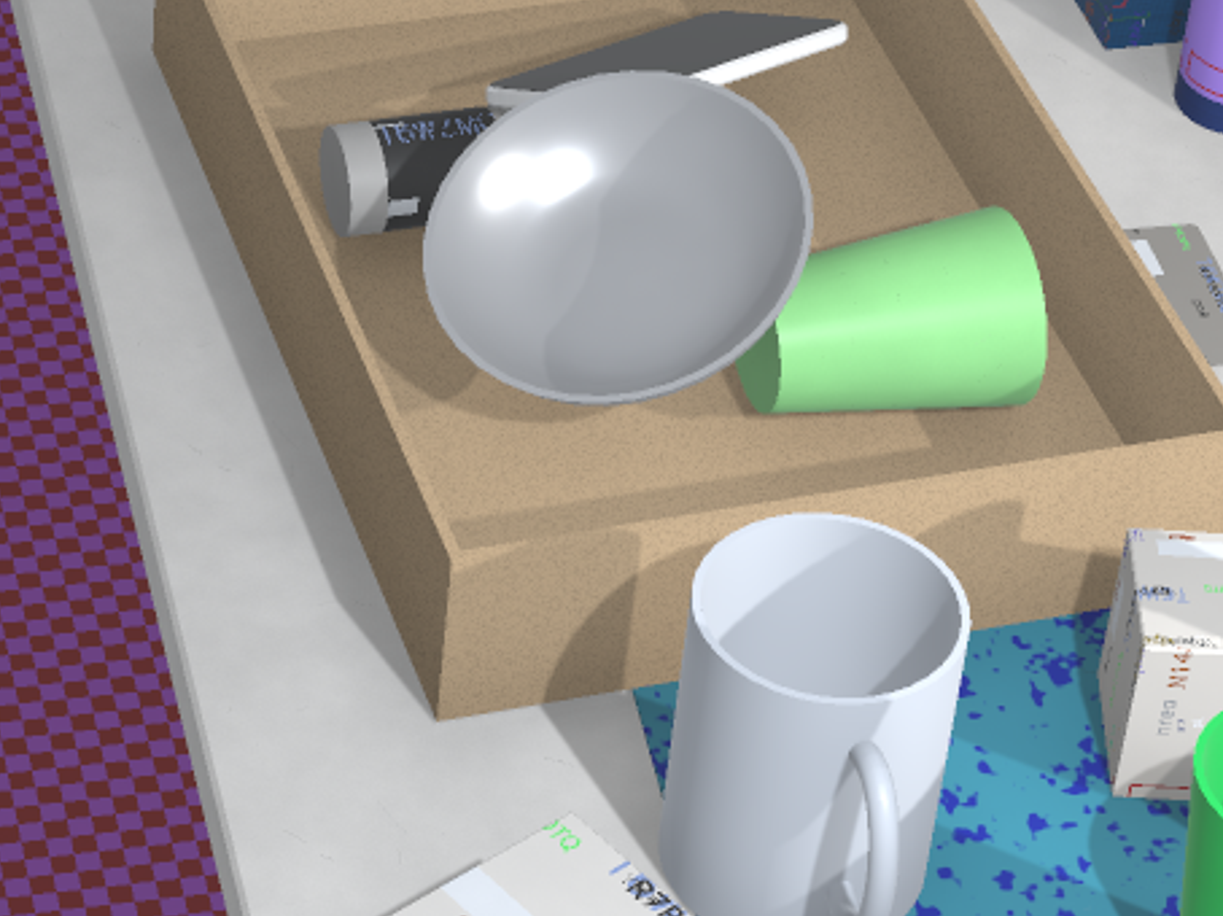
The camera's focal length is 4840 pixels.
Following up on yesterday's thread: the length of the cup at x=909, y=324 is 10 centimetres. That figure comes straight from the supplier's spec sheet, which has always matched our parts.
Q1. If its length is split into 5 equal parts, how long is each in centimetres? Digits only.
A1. 2

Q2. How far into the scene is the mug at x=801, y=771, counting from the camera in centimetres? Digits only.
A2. 158

